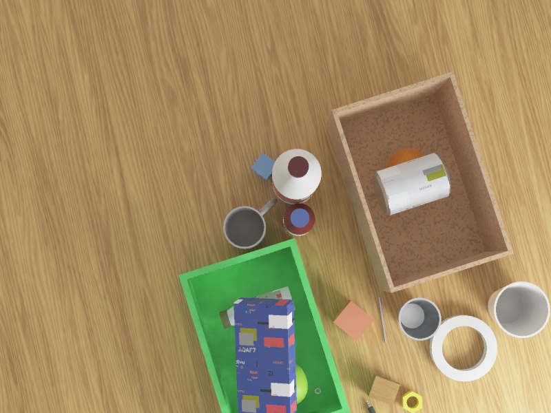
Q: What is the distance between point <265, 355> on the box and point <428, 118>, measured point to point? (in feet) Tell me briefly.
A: Straight-line distance, point <265, 355> on the box to point <428, 118>: 1.6 feet.
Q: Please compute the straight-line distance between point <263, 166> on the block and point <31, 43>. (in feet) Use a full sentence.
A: The straight-line distance between point <263, 166> on the block and point <31, 43> is 1.5 feet.
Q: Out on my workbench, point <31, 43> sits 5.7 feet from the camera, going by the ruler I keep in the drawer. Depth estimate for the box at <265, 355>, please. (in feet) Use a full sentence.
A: In camera coordinates, the box at <265, 355> has a depth of 5.2 feet.
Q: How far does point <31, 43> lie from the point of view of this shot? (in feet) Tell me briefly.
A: Point <31, 43> has a depth from the camera of 5.7 feet.
